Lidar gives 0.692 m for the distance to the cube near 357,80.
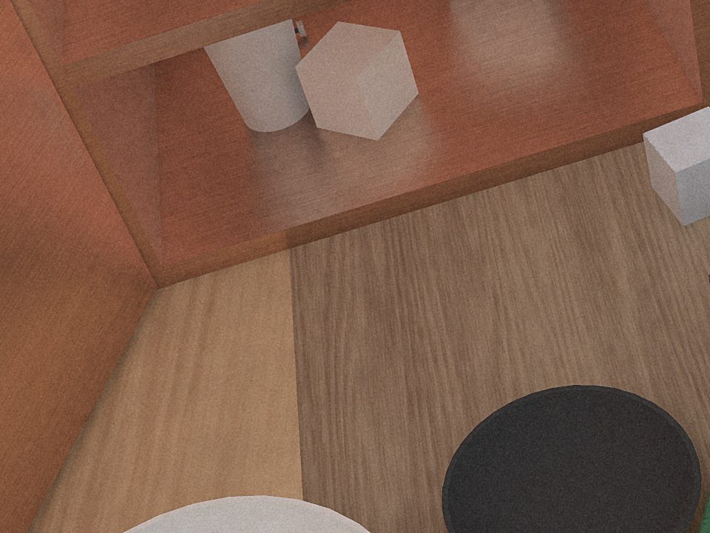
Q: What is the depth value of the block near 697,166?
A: approx. 0.61 m
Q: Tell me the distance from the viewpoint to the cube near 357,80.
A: 0.692 m
